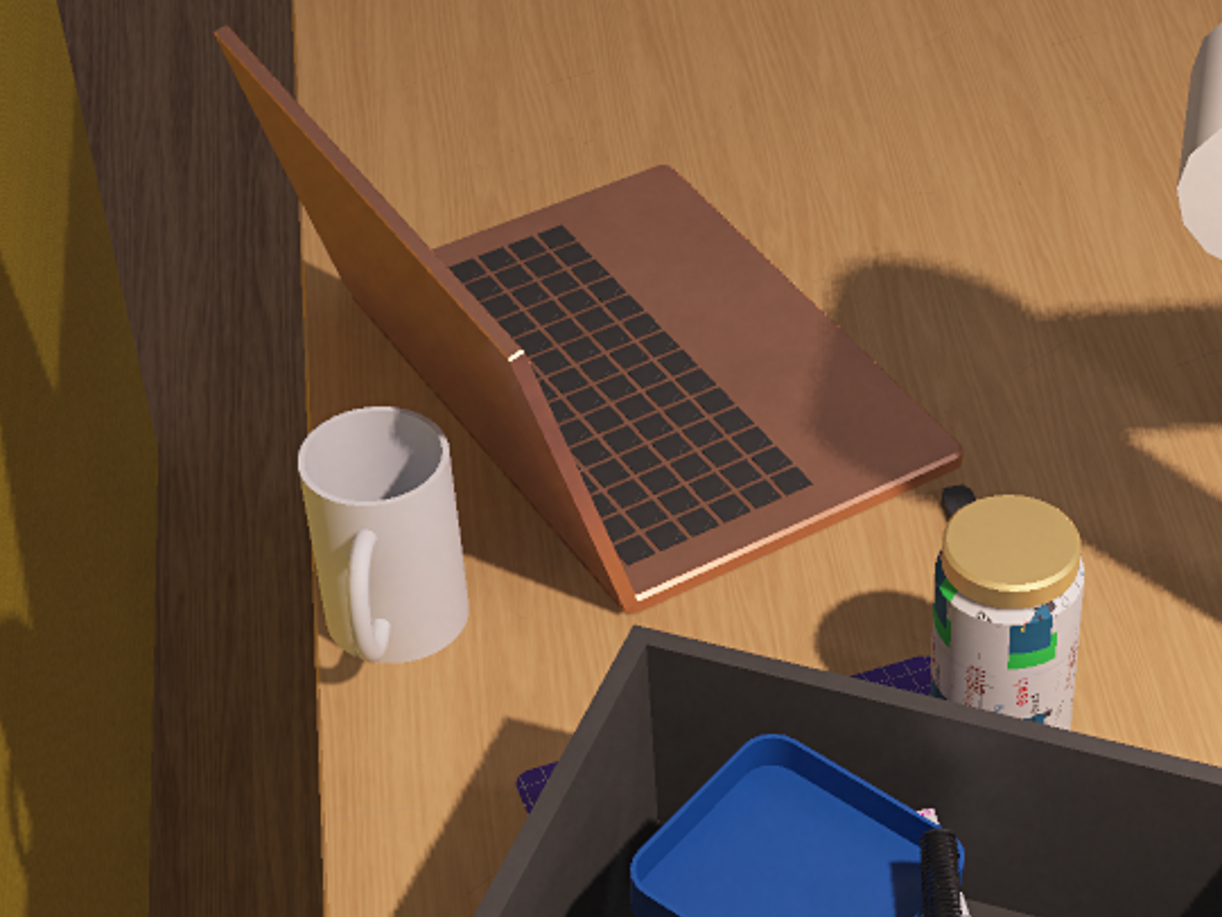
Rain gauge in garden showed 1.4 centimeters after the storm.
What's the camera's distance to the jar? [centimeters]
around 122.8 centimetres
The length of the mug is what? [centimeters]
around 12.3 centimetres
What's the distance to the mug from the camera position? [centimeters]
around 130.6 centimetres
